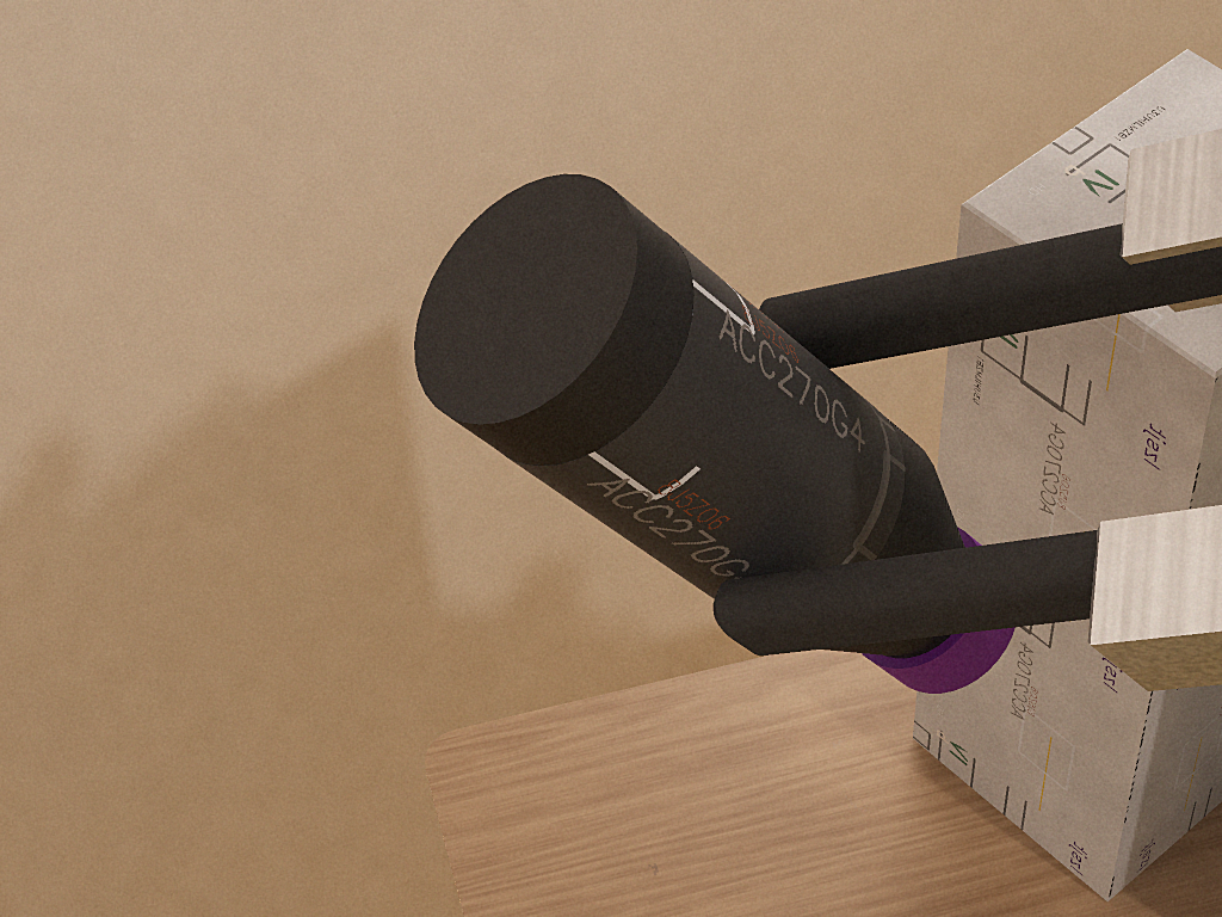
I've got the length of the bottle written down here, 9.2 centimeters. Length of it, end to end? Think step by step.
Physical size = 9.2 cm (given)
Answer: 9.2 cm
